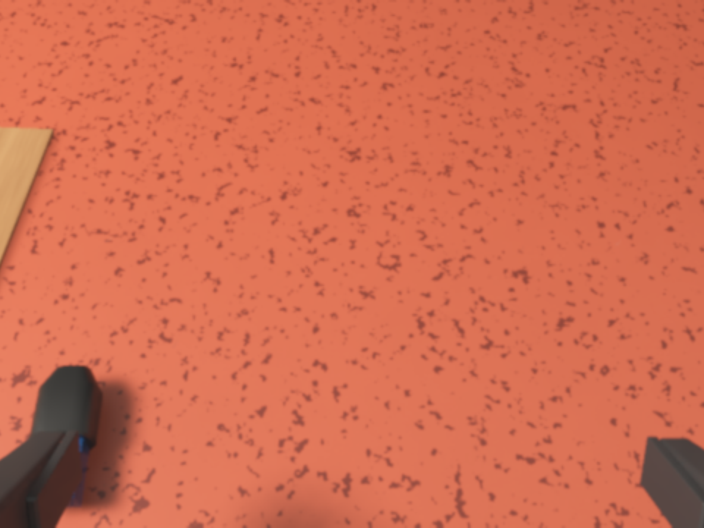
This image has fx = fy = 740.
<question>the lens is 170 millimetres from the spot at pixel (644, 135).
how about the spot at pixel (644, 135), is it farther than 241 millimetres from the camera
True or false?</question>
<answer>false</answer>
